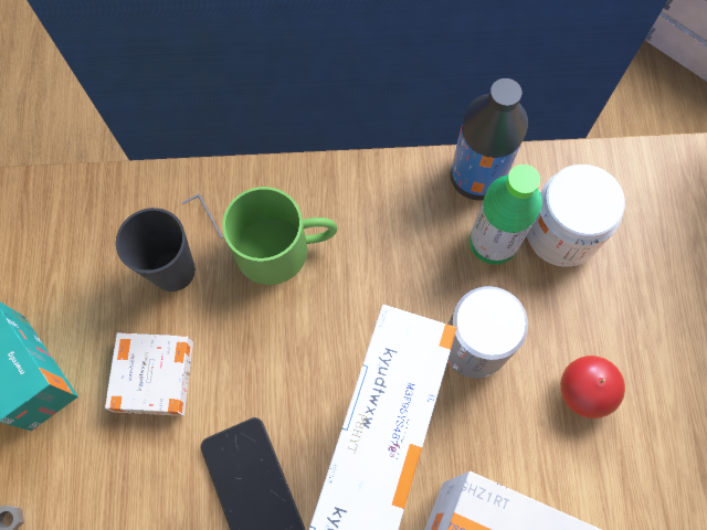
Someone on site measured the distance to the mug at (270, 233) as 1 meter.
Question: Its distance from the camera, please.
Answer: 1 meter

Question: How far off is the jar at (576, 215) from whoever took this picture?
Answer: 0.891 meters

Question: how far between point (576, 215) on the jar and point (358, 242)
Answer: 0.28 meters

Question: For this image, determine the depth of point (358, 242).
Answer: 1 meter

